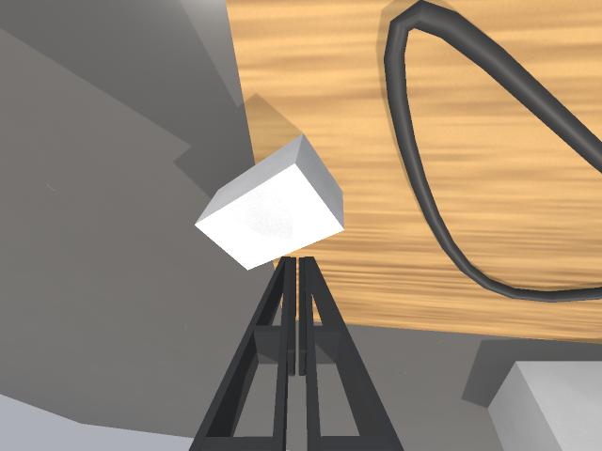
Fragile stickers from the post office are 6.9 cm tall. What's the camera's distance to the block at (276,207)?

About 8.8 cm.

